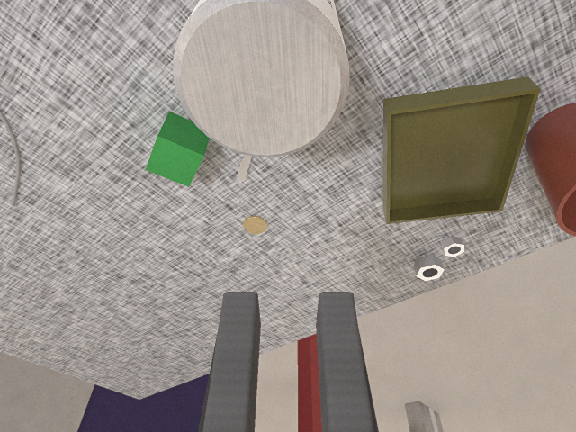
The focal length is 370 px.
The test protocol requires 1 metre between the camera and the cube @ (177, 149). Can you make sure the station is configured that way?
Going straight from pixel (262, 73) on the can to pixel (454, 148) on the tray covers 0.21 metres.
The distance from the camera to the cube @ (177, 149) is 0.27 metres.
